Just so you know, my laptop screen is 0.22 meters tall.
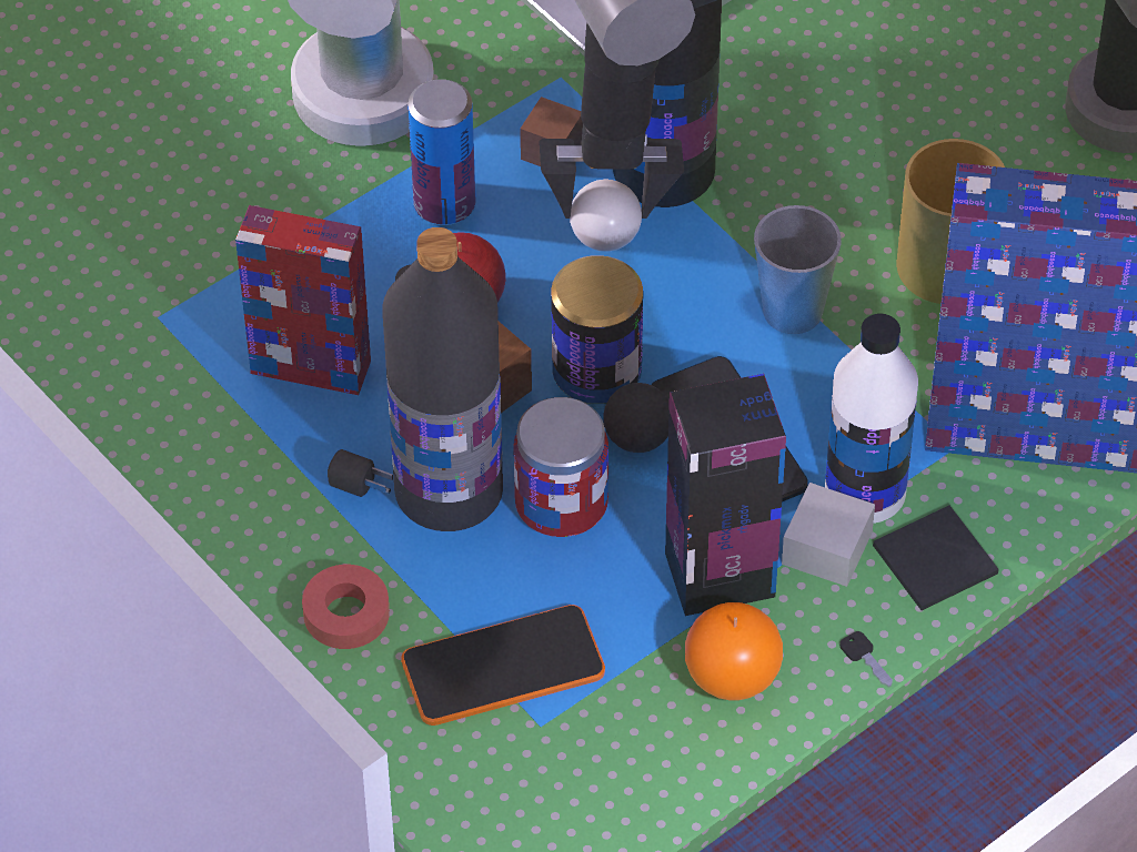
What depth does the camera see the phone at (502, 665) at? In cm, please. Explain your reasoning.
Actual size ≈ 14.9 cm
Edge pixels: (411, 689), (594, 639)
Size in pixels = sqrt((594 - 411)^2 + (689 - 639)^2) = 190 px
Focal length ≈ 3960 px
Depth = focal length * actual size / size in pixels = 3960 * 14.9 / 190 = 310.5 cm
